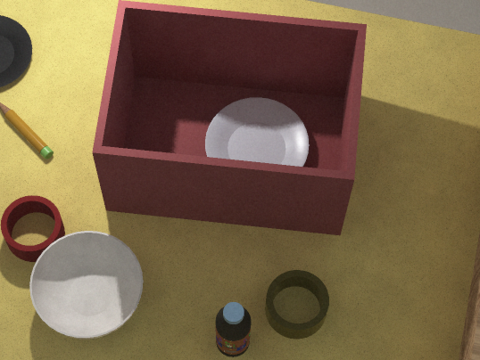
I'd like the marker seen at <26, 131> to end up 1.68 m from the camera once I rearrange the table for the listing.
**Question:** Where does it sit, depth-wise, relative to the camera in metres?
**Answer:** 1.95 m

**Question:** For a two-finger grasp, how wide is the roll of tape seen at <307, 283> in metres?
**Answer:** 0.09 m

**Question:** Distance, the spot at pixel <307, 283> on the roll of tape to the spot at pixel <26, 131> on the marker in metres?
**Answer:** 0.53 m

